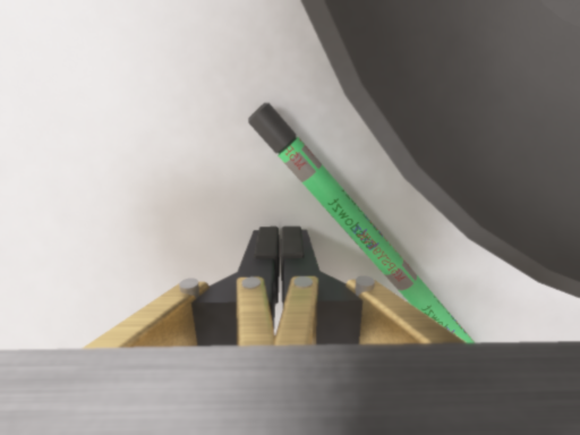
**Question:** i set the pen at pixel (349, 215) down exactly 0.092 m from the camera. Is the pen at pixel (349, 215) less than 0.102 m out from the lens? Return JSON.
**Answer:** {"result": true}

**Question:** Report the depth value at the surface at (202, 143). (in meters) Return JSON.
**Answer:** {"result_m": 0.094}

